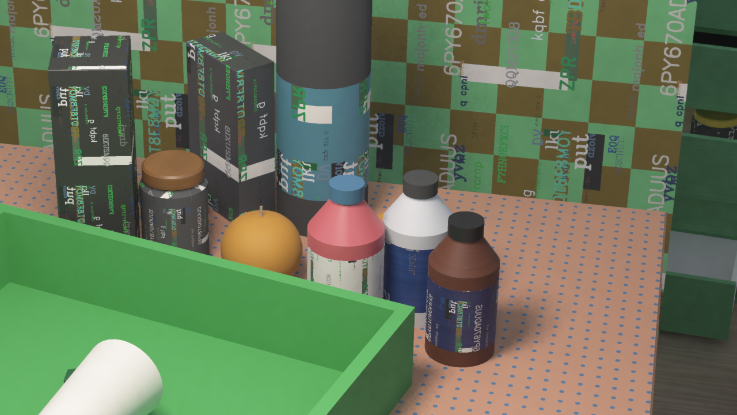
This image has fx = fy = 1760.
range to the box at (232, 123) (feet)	5.4
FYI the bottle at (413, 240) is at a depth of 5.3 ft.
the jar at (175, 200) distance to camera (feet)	5.5
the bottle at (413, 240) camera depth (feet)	5.3
